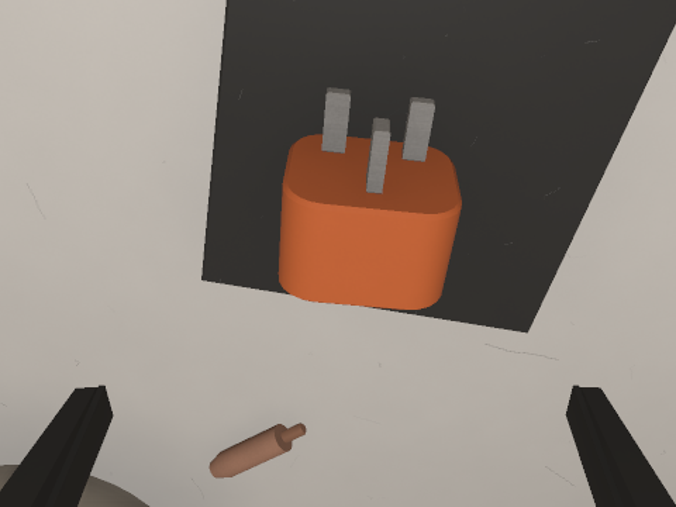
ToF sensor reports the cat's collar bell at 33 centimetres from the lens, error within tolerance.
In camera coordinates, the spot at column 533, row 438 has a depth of 30.5 centimetres.
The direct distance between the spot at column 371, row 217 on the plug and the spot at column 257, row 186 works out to 5.4 centimetres.
